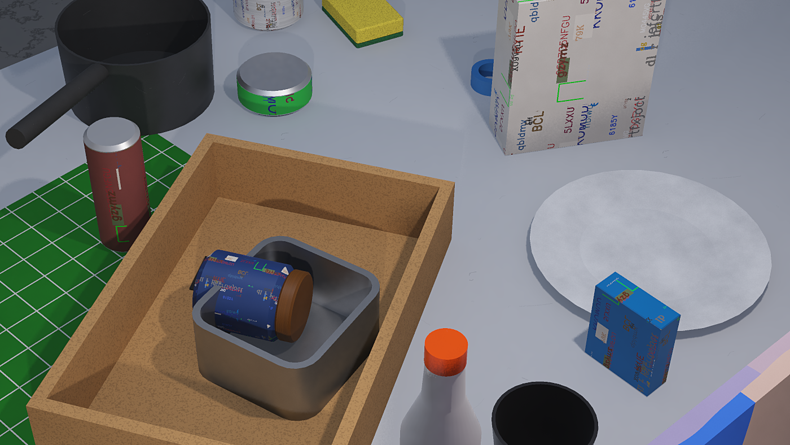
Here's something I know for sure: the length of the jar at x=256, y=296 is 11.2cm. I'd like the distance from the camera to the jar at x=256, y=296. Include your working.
Physical size = 11.2 cm (your figure)
Edge pixels: (194, 284), (309, 309)
Size in pixels = √((309 − 194)² + (309 − 284)²) = 118 px
Focal length ≈ 1330 px
Depth = focal length × physical size / size in pixels = 1330 × 11.2 / 118 = 126.2 cm
